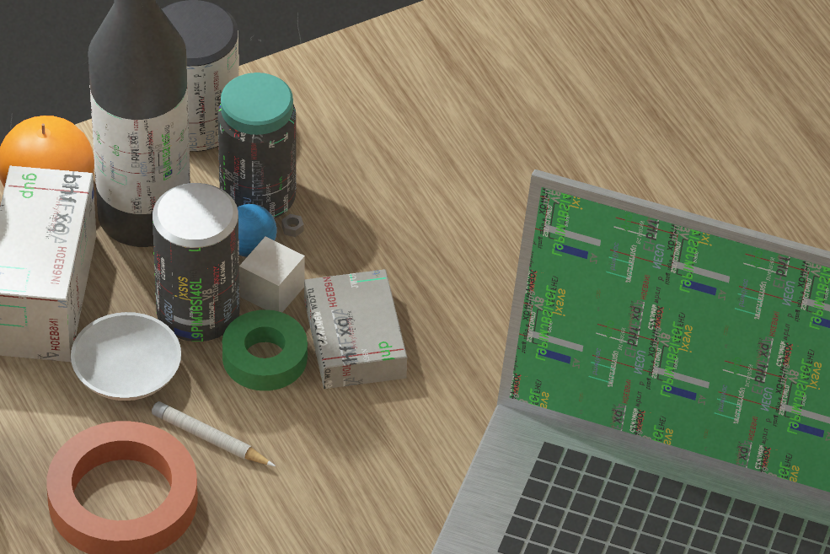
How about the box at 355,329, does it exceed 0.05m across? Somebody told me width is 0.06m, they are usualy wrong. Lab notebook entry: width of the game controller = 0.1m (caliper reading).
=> Yes
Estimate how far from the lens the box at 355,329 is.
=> 2.87m
